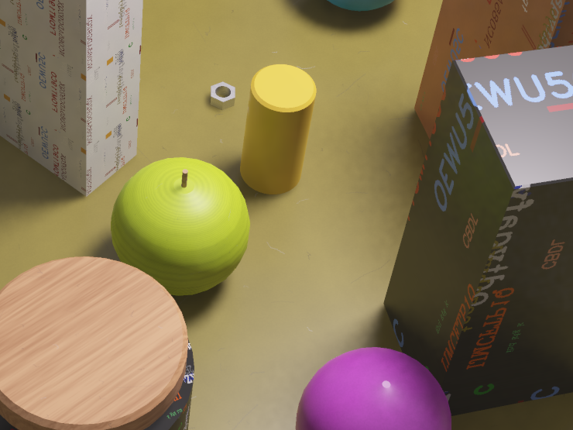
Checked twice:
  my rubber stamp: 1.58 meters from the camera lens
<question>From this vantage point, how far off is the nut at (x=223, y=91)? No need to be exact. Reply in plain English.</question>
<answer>The nut at (x=223, y=91) is at a depth of 0.76 meters.</answer>
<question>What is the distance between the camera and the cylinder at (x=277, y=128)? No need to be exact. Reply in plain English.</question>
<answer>Along the camera's viewing axis, the cylinder at (x=277, y=128) is 0.69 meters out.</answer>
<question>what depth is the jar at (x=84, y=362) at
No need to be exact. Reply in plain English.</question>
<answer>The jar at (x=84, y=362) has a depth from the camera of 0.52 meters.</answer>
